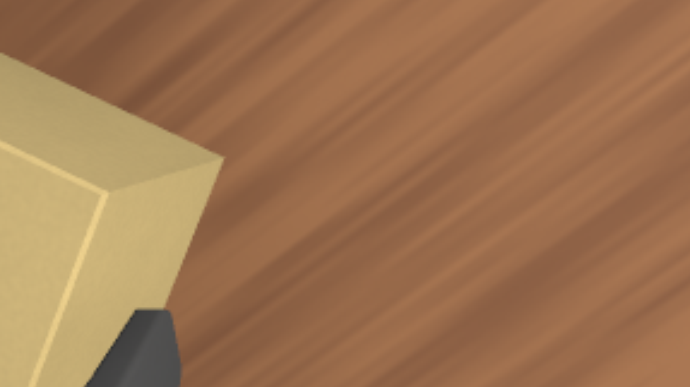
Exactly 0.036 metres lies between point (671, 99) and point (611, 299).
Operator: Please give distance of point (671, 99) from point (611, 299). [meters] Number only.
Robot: 0.036
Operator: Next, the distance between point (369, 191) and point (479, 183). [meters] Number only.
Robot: 0.02
